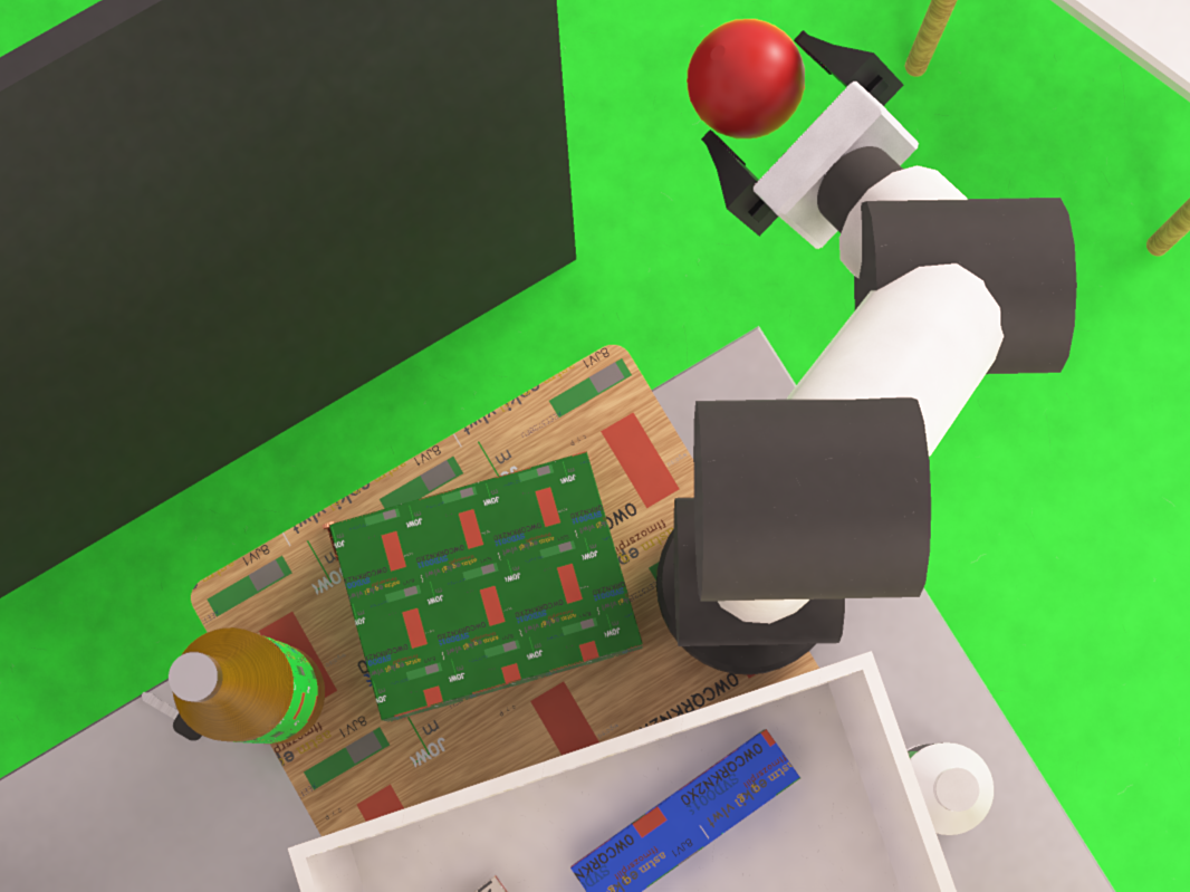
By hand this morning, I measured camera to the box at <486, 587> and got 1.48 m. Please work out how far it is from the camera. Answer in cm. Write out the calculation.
Distance from the camera = 148.0 cm (as stated)
No estimate is needed, so the answer is 148.0 cm.
